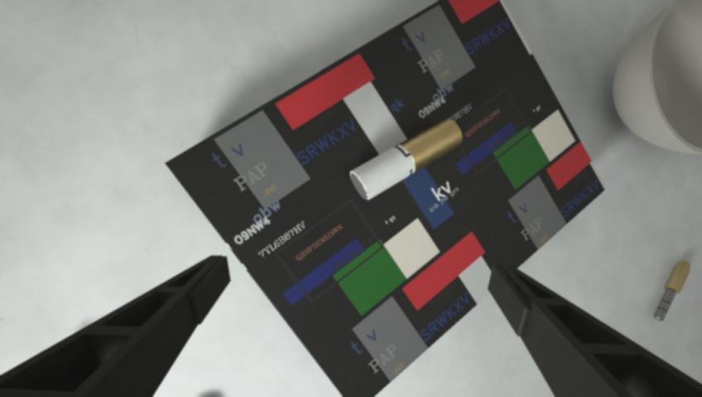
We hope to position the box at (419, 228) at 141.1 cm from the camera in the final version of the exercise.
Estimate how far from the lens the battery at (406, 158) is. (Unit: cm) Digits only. 15.4
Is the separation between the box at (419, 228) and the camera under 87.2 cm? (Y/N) Y.
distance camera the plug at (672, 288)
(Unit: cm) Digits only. 25.4
